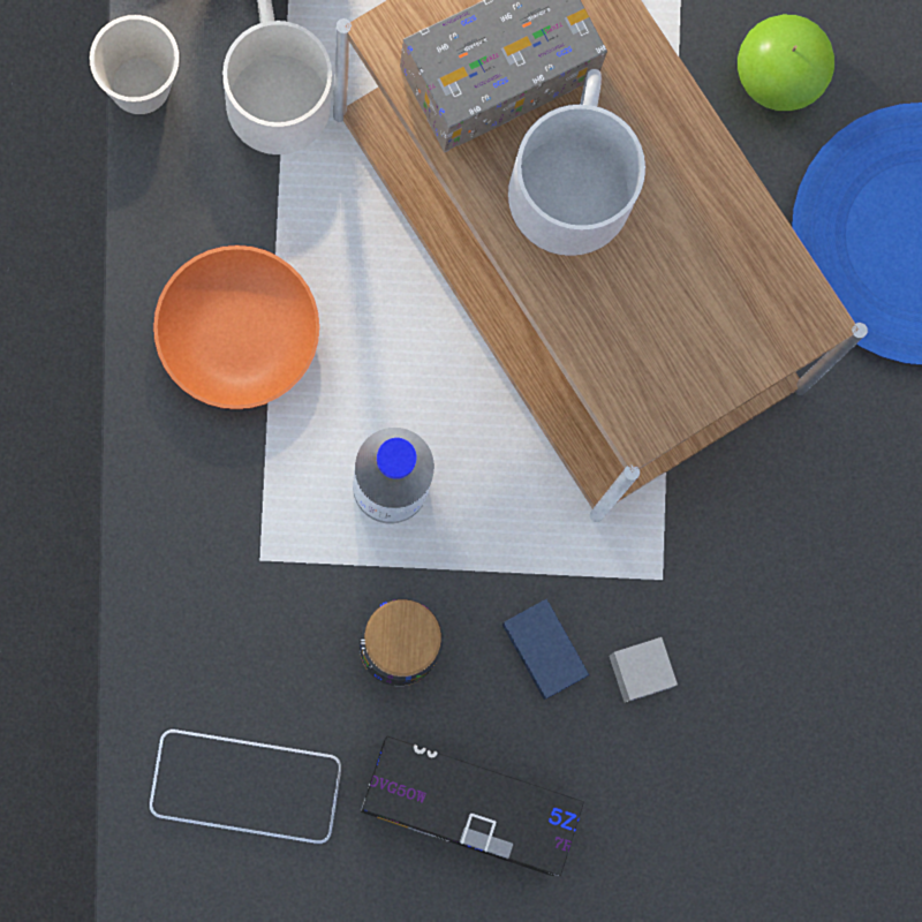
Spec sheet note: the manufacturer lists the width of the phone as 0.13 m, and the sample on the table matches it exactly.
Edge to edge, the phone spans 0.13 m.
